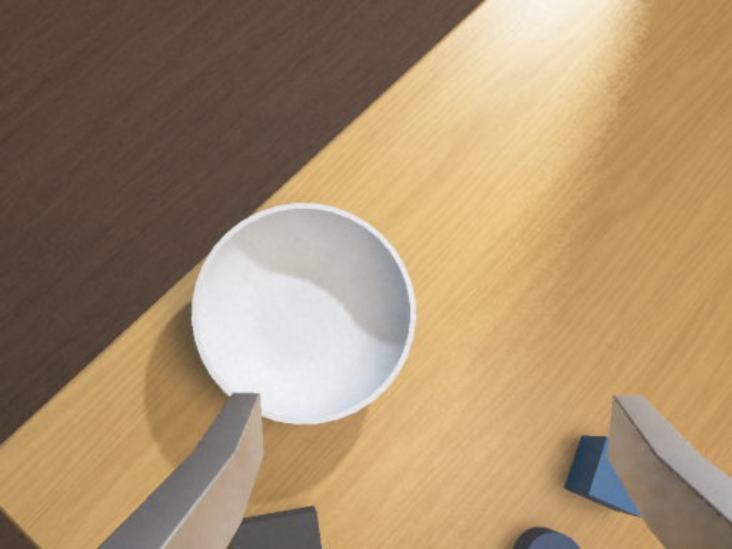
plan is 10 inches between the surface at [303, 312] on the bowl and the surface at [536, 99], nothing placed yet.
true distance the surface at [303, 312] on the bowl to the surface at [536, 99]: 8.3 inches.
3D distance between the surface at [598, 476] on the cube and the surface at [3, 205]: 47.6 inches.
